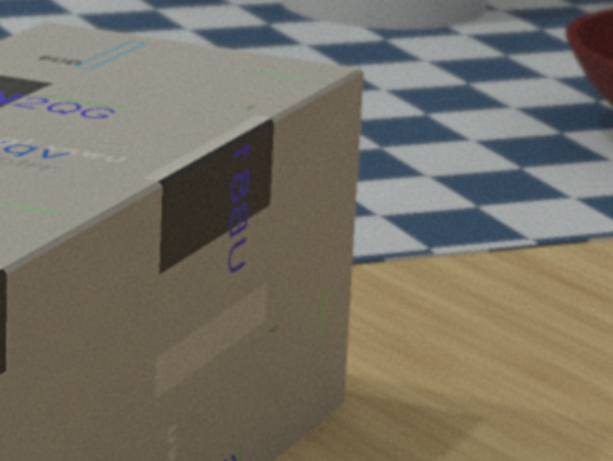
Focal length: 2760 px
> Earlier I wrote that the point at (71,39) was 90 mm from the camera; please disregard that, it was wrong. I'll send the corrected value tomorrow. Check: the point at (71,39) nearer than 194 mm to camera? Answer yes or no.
No
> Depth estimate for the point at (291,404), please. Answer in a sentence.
The camera is 526 mm from the point at (291,404).
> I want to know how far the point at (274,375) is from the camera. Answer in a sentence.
I'd say 515 mm.
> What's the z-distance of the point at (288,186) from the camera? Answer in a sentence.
It's roughly 506 mm from the lens.
